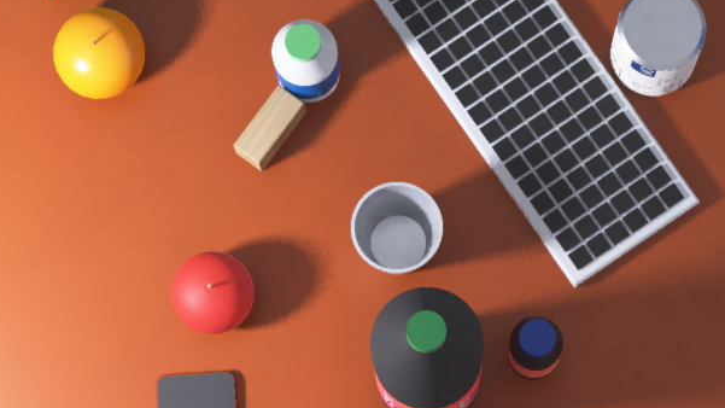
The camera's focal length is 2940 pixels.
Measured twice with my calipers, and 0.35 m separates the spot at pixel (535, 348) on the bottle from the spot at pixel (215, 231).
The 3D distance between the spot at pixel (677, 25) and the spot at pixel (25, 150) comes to 0.64 m.
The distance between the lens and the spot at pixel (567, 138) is 2.8 m.
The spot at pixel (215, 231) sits 2.81 m from the camera.
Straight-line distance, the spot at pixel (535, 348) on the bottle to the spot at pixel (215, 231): 0.35 m.
